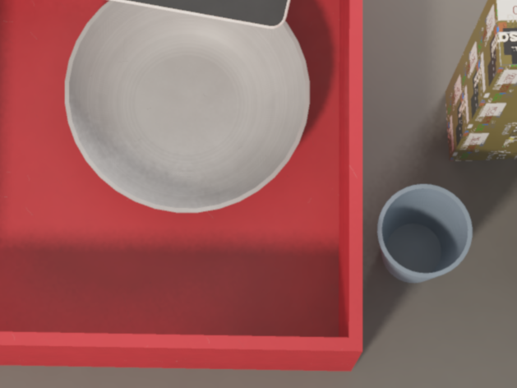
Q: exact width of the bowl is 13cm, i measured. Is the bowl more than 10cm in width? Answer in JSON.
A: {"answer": true}
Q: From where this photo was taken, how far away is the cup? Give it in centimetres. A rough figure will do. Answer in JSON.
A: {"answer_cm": 145}
